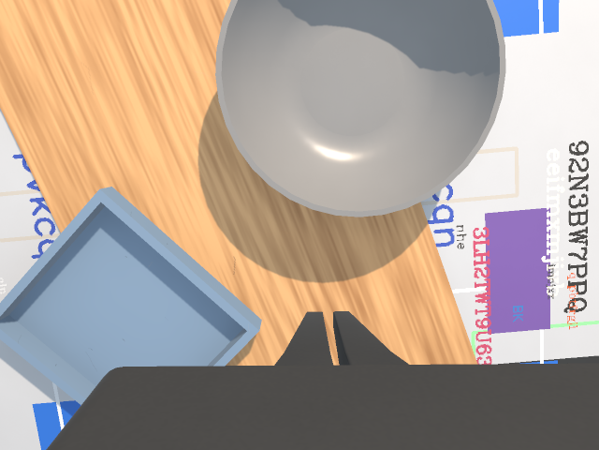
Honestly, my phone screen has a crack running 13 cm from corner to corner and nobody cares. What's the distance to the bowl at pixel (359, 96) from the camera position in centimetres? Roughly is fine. About 27 cm.
